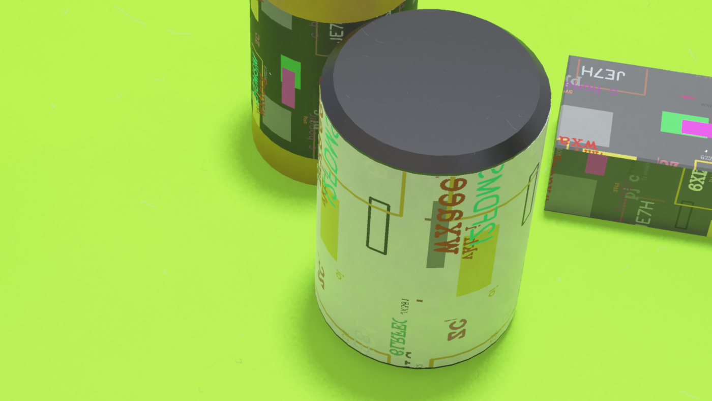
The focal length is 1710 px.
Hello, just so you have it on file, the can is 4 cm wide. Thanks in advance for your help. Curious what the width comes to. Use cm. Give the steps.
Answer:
Physical span = 4.0 cm (as stated)
So the width is 4.0 cm.
